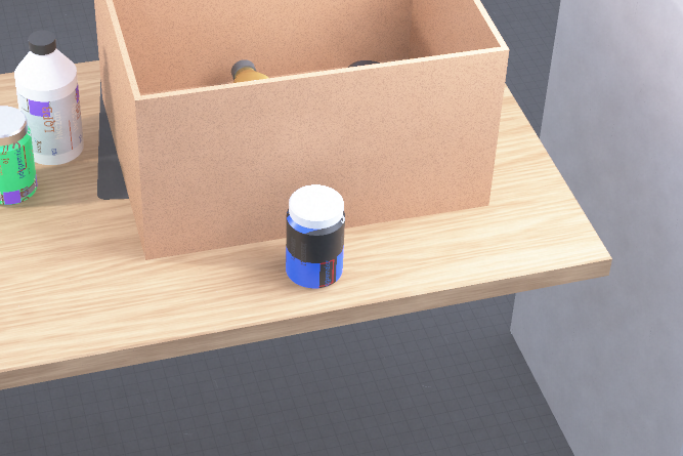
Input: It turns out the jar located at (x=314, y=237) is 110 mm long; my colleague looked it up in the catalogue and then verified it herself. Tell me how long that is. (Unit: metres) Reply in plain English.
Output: The span of the jar located at (x=314, y=237) along its longest direction is 0.11 m.
